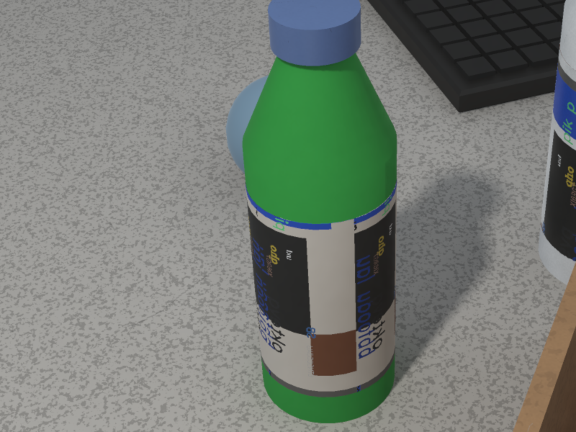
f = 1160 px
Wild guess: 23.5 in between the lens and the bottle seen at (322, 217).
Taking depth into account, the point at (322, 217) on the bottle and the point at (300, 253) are 0.7 in apart.
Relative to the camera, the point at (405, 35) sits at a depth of 26.6 in.
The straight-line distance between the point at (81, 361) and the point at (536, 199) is 9.1 in.
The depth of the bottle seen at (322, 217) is 15.5 in.
